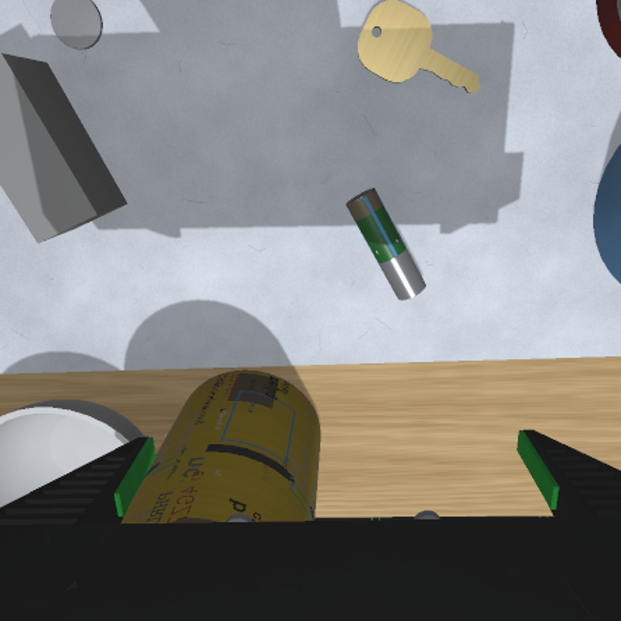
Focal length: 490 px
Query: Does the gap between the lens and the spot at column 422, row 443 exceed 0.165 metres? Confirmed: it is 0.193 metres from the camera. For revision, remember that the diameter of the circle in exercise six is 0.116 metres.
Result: Yes
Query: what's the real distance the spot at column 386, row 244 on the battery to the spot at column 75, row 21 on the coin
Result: 0.113 metres
